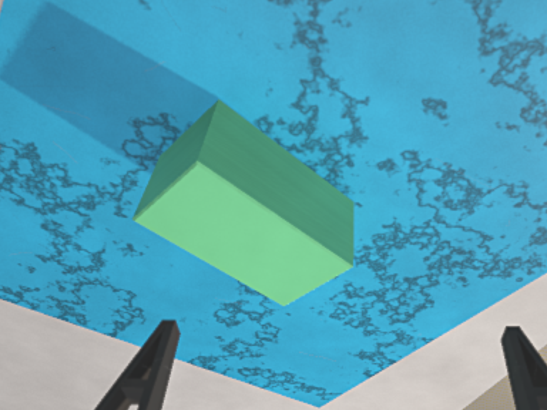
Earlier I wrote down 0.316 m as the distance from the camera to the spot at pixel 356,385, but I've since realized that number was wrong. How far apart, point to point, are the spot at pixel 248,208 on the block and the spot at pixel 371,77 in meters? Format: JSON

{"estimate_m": 0.067}

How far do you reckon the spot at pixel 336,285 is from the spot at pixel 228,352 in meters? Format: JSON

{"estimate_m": 0.105}

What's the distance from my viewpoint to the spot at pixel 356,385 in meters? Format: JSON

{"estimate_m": 0.366}

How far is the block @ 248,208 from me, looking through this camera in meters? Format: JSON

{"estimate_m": 0.192}

